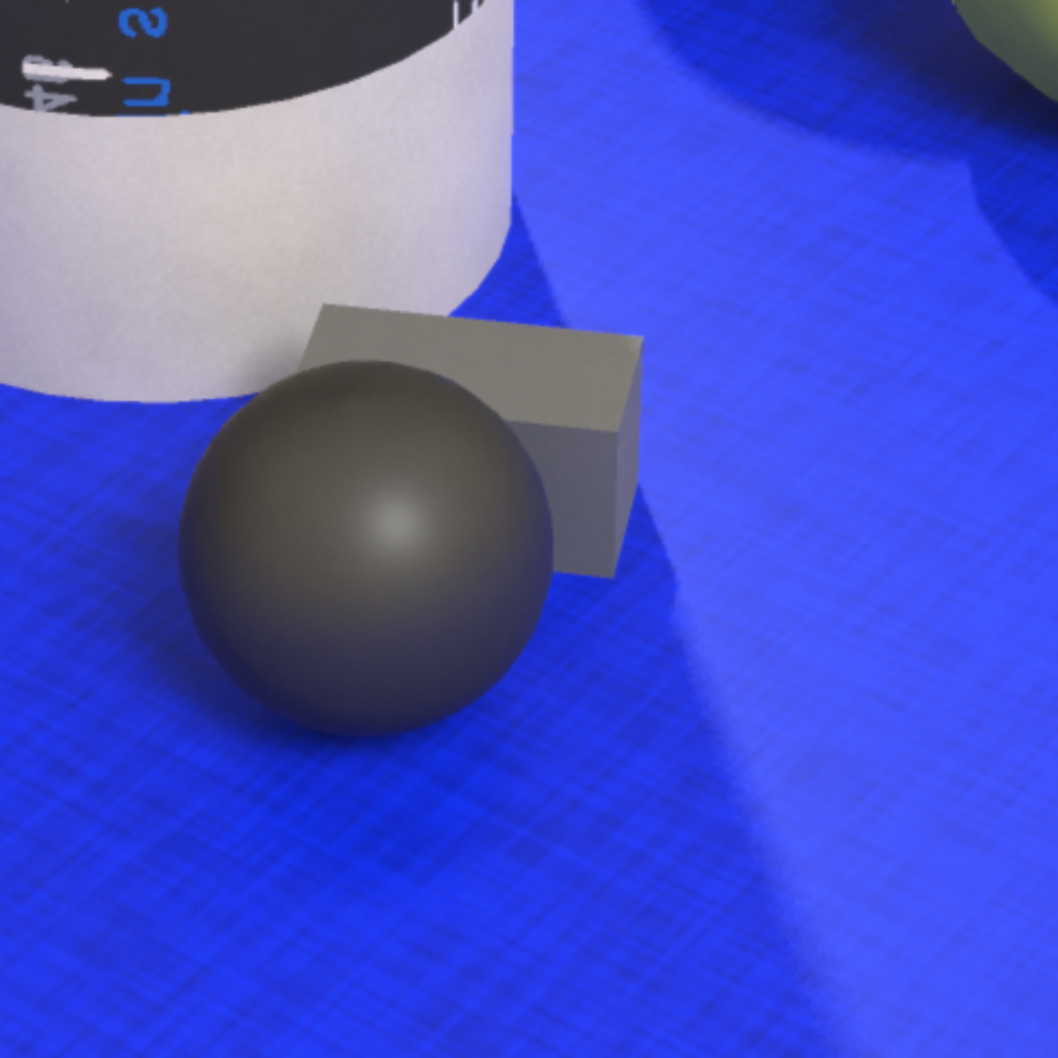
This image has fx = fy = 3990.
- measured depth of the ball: 15.8 inches
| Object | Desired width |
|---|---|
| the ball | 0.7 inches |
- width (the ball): 1.5 inches
